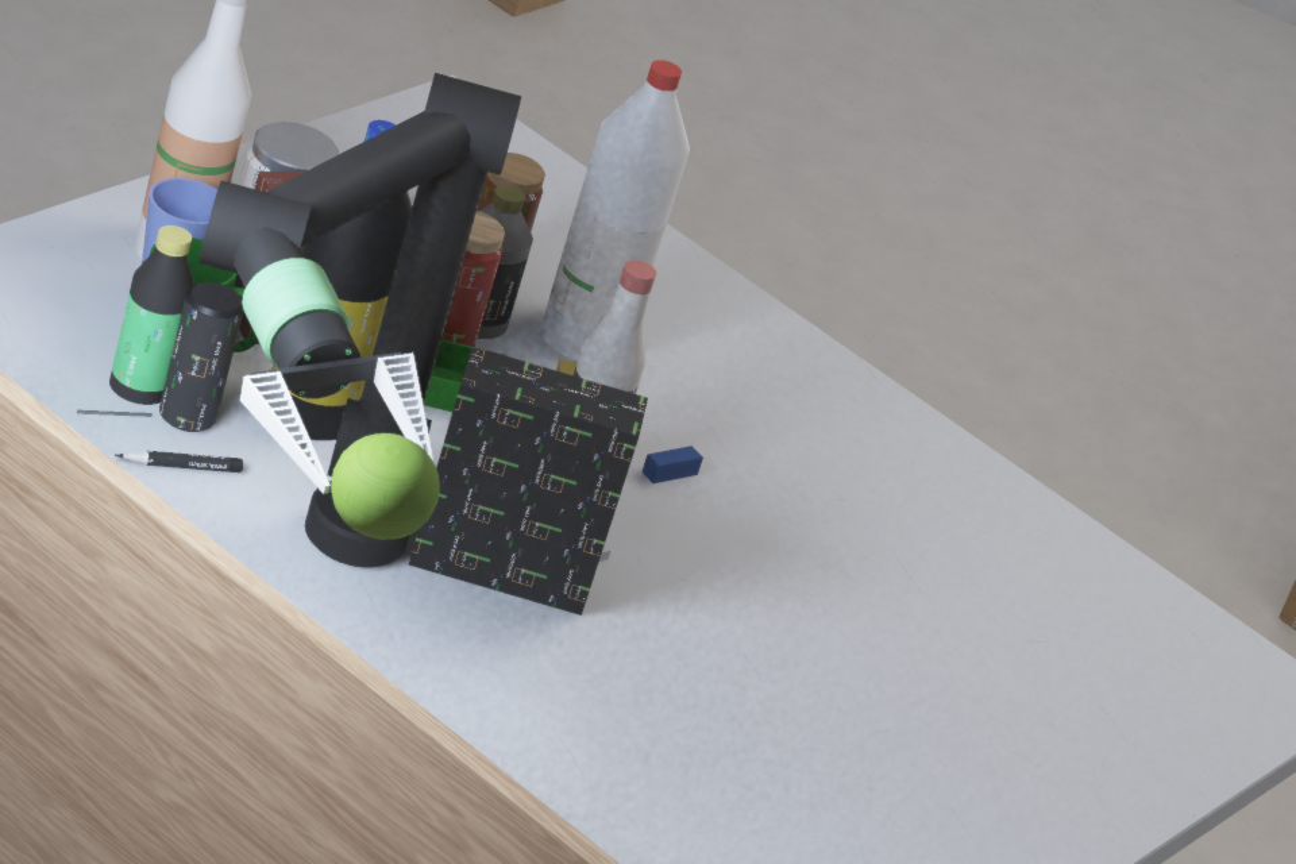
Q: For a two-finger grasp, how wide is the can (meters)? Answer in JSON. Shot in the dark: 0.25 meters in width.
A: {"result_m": 0.05}
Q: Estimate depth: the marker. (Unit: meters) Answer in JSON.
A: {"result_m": 3.49}
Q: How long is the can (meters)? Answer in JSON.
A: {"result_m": 0.14}
